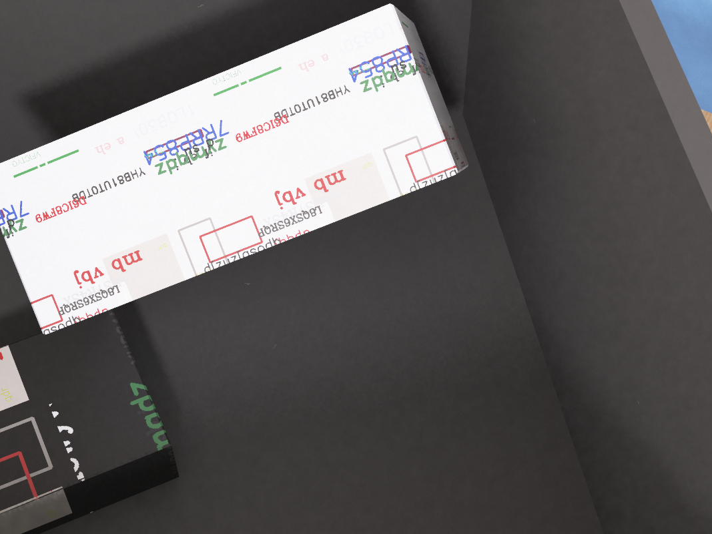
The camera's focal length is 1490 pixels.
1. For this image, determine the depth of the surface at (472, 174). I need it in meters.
0.685
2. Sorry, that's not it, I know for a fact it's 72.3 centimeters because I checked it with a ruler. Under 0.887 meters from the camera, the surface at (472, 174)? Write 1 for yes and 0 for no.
1
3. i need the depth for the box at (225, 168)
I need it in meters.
0.549
